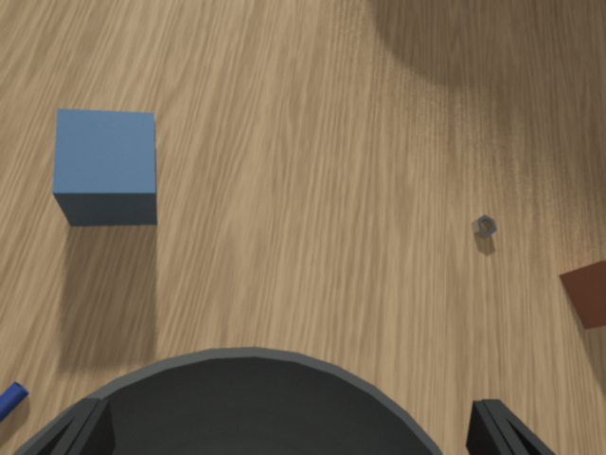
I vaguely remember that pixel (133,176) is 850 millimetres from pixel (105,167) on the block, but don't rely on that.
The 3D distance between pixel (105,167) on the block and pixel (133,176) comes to 10 millimetres.
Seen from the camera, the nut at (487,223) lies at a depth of 230 millimetres.
